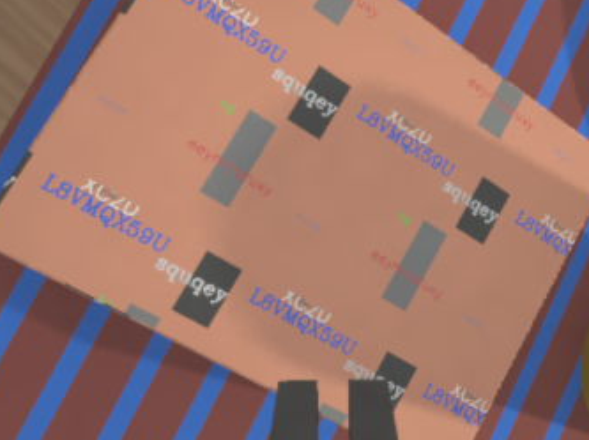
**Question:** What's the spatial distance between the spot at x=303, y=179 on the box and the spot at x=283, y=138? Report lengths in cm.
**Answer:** Around 1.2 cm.

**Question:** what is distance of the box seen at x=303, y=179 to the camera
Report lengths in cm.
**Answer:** Around 15.9 cm.

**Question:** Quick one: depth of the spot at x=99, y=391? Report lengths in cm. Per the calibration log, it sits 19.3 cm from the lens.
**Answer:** 19.3 cm.

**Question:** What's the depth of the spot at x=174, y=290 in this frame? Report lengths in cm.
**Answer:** Around 15.4 cm.

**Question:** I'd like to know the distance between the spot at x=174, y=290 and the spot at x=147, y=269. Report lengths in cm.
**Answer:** Around 0.8 cm.

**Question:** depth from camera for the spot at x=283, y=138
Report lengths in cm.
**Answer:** Around 15.7 cm.

